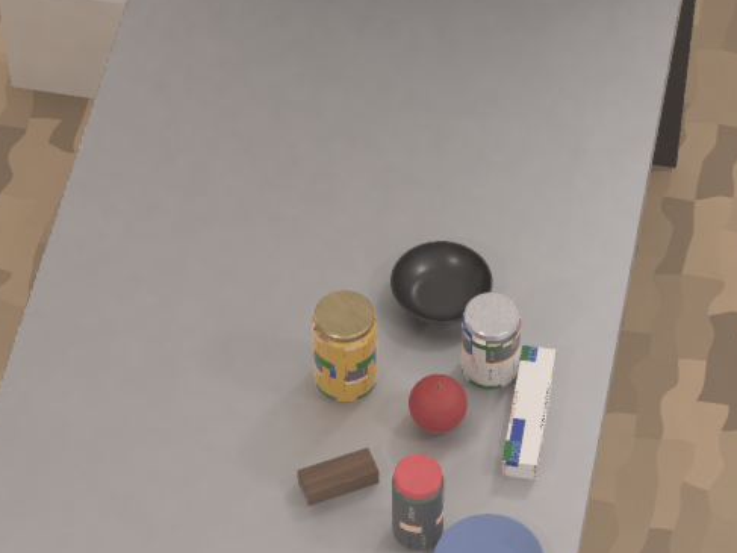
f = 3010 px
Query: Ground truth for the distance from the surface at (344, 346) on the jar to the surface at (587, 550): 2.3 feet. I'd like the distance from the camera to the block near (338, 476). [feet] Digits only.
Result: 10.2
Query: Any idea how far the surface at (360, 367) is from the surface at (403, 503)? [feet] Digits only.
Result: 0.6
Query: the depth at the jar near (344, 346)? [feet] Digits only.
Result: 10.2
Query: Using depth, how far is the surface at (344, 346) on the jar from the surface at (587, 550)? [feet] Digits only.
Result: 2.3
